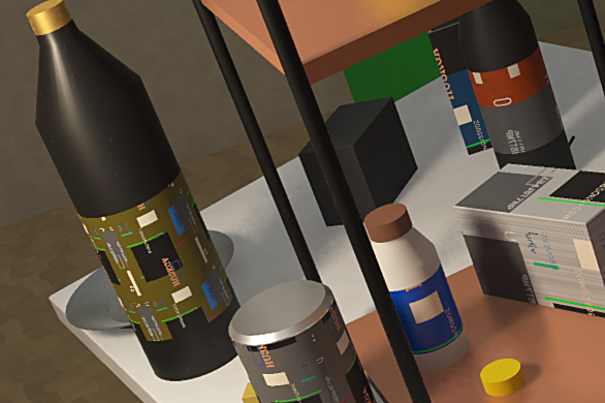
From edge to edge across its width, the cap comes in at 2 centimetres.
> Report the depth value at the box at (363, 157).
roughly 96.1 centimetres
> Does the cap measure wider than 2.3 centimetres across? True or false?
false
